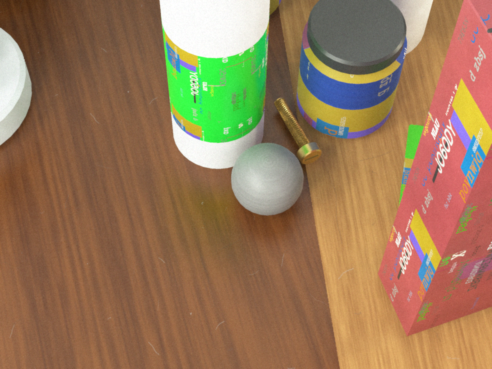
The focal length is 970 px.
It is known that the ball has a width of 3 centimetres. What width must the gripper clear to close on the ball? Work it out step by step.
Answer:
True size ≈ 3.0 cm (as stated)
Answer: 3.0 cm
